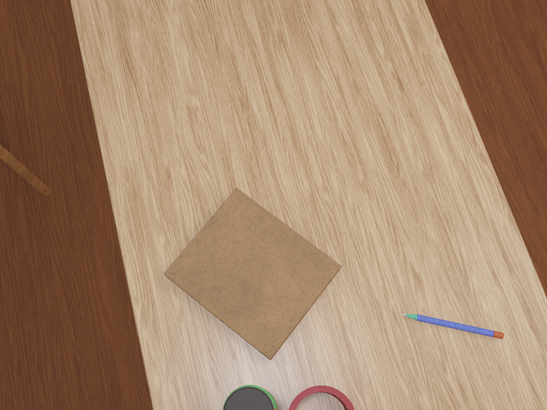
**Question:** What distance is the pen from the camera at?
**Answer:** 870 mm.

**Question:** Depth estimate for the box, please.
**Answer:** 881 mm.

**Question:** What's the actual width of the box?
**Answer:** 199 mm.

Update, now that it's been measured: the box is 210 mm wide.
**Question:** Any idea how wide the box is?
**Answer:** 210 mm.

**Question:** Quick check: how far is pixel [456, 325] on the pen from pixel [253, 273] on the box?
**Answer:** 319 mm.

